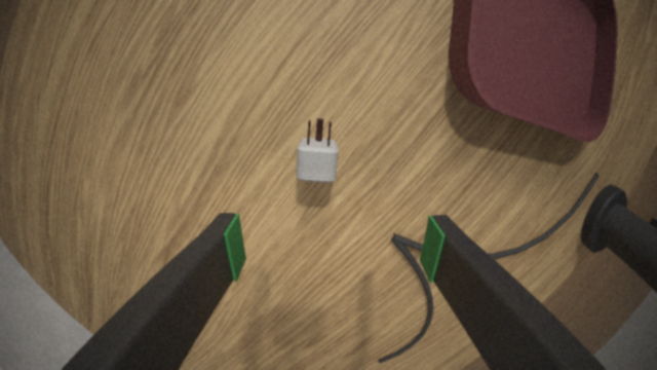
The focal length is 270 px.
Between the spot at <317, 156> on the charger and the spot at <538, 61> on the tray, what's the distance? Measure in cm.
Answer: 19.9
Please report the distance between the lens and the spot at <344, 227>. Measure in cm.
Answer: 21.6
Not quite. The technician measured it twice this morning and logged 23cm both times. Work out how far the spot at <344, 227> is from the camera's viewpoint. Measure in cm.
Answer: 23
